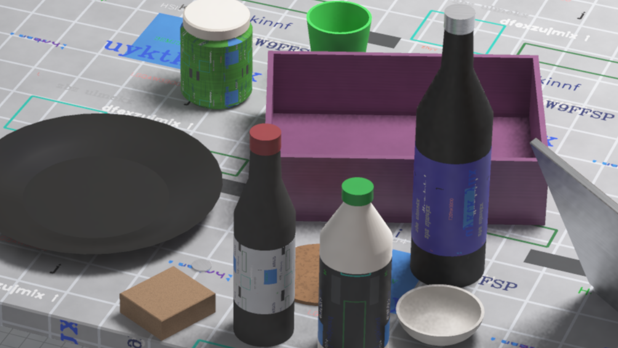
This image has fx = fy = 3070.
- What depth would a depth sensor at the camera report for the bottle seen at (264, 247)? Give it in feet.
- 9.7 ft.
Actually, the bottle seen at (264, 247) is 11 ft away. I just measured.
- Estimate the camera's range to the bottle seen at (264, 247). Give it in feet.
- According to the information above, 11 ft.
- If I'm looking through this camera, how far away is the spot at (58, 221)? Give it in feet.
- 11.9 ft from the camera.
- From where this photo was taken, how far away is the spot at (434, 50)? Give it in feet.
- The camera is 13 ft from the spot at (434, 50).
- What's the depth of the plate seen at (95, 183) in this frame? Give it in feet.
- The camera is 12.1 ft from the plate seen at (95, 183).
